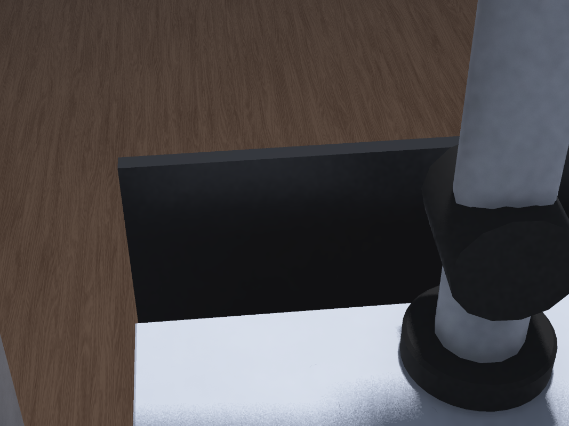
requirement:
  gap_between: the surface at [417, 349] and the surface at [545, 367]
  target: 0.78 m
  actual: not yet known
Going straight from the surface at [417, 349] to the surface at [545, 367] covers 0.114 m.
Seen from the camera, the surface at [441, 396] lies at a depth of 0.851 m.
